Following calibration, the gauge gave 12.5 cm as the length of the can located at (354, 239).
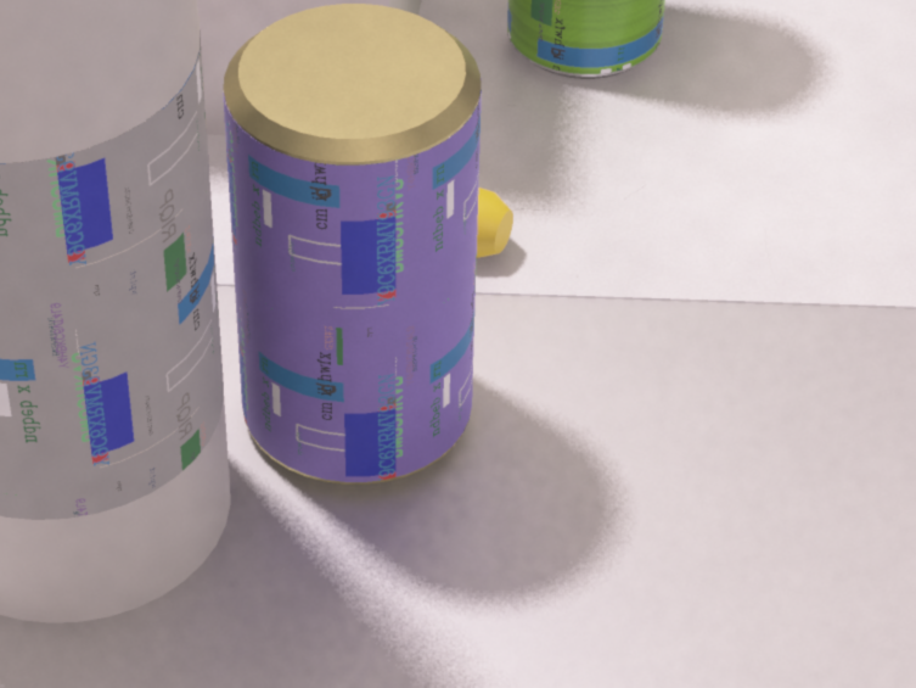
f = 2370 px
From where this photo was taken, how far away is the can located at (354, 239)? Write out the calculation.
Actual size = 12.5 cm, as given
Edge pixels: (352, 4), (352, 484)
Size in the image = 484 - 4 = 480 px
Depth = focal length * actual size / size in the image = 2370 * 12.5 / 480 = 61.7 cm
